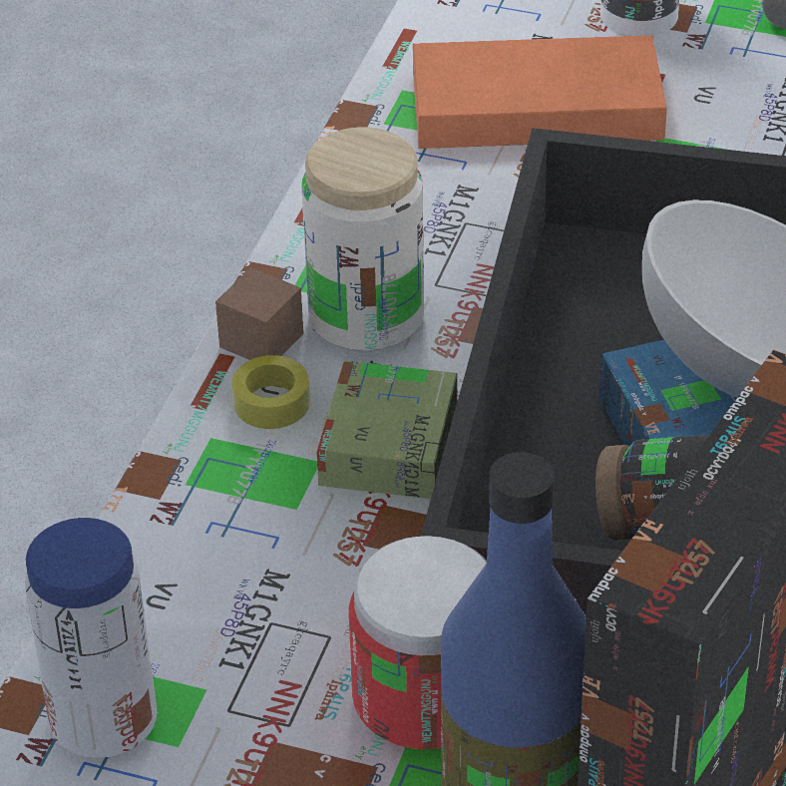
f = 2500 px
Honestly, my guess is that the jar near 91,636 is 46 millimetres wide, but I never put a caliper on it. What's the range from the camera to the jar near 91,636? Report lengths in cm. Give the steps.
True size ≈ 6.0 cm
Edges: (35, 644), (146, 630)
Apparent size = √((146 - 35)² + (644 - 630)²) = 112 px
Depth = focal length × true size / apparent size = 2500 × 6.0 / 112 = 133.9 cm
